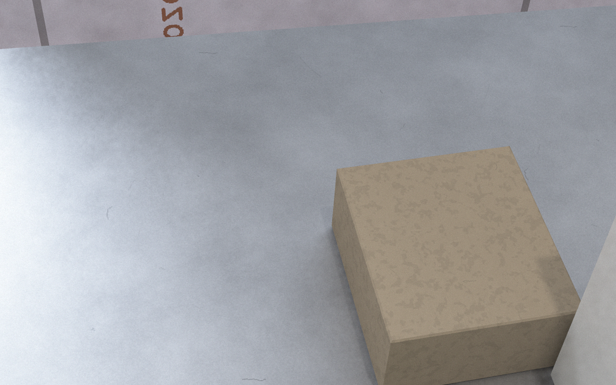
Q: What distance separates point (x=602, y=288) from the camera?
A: About 40.4 cm
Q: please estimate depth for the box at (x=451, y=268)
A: About 45.2 cm
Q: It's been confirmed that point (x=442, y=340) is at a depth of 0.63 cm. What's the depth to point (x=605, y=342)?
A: About 40.7 cm
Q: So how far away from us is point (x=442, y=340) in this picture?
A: 0.63 cm can't be right. It looks like about 43.4 cm.
